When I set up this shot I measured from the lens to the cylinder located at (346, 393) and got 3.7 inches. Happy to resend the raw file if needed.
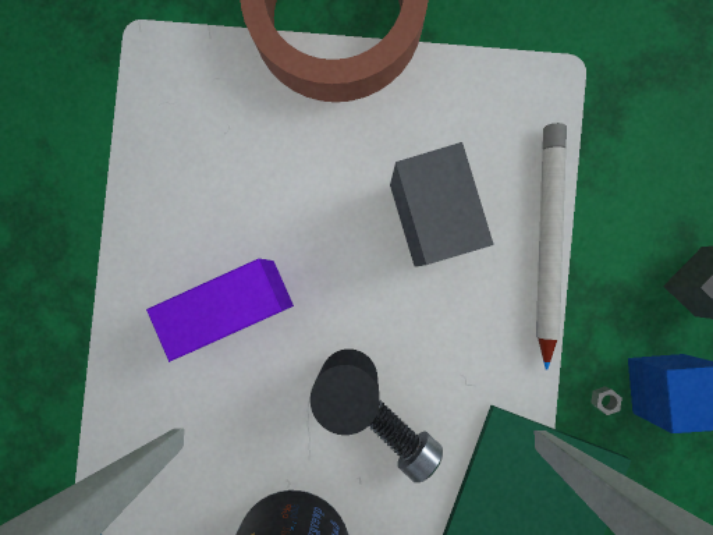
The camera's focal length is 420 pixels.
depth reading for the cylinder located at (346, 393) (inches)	3.7
